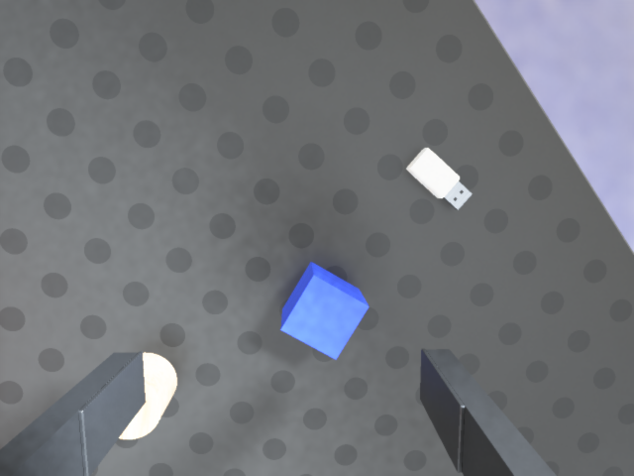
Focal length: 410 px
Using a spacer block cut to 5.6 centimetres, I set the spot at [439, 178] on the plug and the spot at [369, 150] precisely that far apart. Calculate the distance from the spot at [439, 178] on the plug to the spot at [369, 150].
5.6 centimetres
